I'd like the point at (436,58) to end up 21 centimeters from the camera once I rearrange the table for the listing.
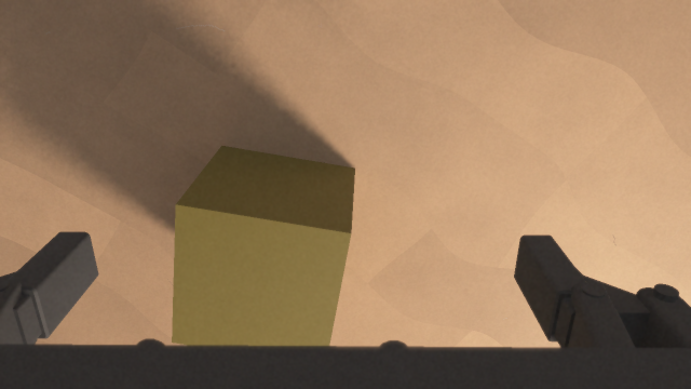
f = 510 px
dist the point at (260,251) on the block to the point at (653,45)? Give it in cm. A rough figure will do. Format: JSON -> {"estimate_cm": 13}
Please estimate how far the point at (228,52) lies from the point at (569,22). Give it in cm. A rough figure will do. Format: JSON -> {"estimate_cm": 11}
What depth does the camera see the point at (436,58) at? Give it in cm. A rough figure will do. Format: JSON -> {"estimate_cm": 16}
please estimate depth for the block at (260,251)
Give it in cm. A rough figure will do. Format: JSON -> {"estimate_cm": 14}
